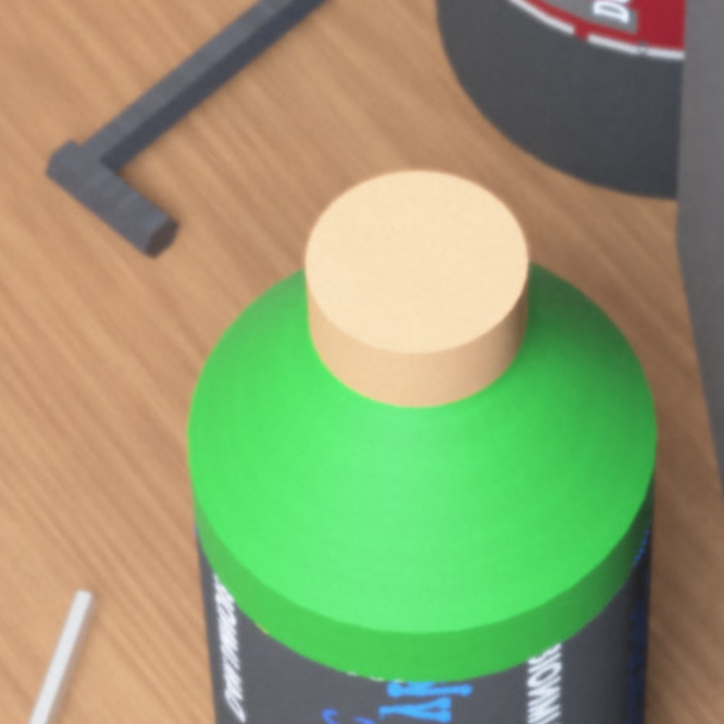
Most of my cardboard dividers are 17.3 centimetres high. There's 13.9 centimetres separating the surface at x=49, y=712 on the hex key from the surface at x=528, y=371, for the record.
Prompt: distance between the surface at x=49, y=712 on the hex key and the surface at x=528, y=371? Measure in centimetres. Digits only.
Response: 13.9

